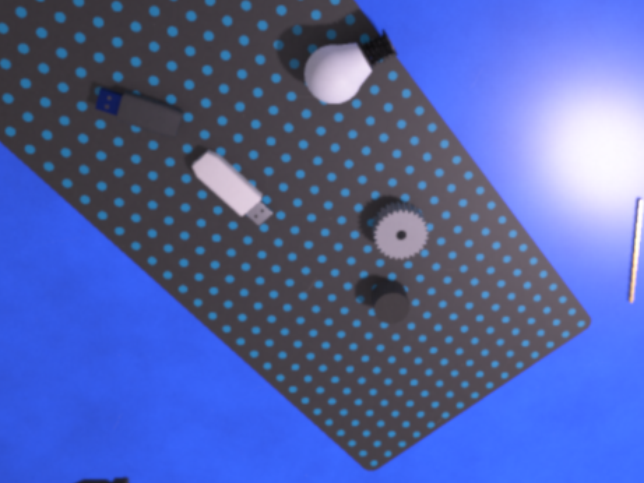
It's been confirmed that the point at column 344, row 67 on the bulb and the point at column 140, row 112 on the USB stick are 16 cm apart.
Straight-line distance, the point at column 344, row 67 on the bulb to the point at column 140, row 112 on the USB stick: 16 cm.
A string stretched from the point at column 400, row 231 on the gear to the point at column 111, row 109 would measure 25.2 cm.
